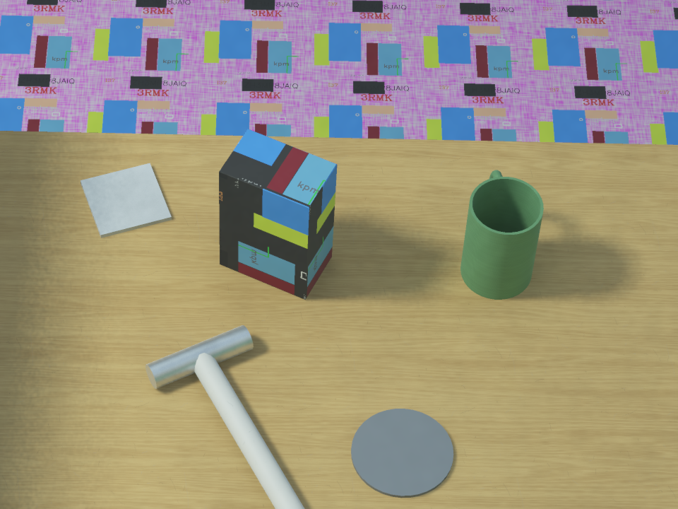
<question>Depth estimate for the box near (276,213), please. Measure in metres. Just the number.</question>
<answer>2.24</answer>
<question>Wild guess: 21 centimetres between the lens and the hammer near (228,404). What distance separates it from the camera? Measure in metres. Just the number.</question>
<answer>2.22</answer>
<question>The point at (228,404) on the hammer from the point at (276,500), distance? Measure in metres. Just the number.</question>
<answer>0.12</answer>
